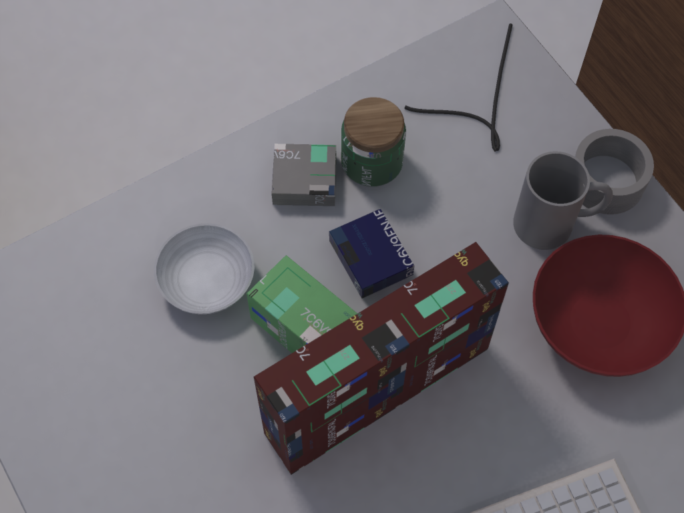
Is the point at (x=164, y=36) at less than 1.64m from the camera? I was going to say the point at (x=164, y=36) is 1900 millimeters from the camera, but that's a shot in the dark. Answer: No.
